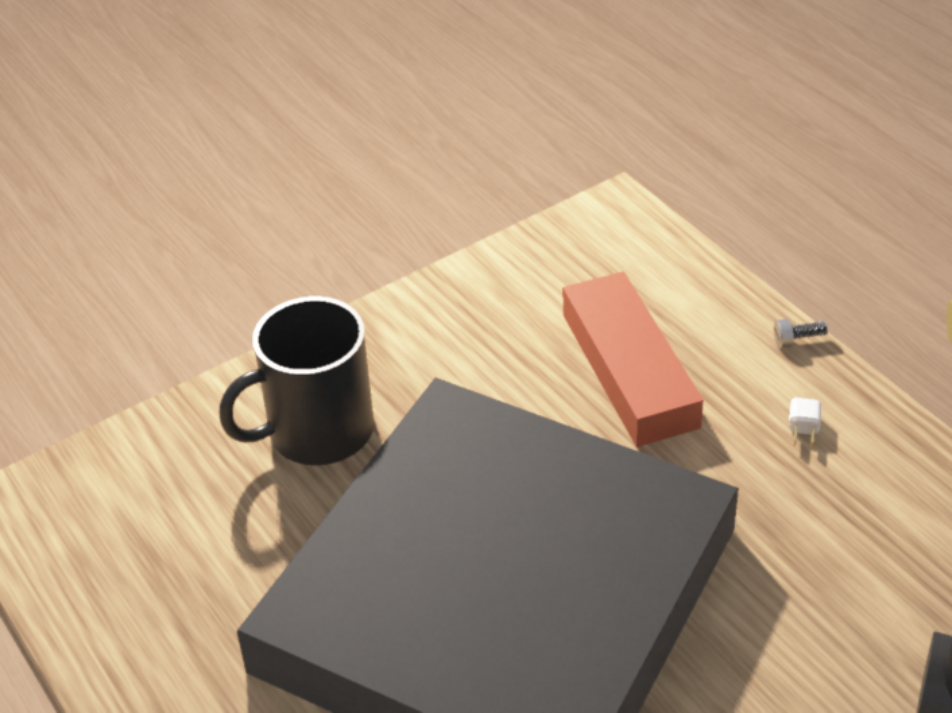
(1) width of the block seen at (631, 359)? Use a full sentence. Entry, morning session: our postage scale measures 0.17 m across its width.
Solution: The span of the block seen at (631, 359) from edge to edge is 0.061 m.
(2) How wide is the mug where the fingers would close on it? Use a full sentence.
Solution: The width of the mug is 0.091 m.
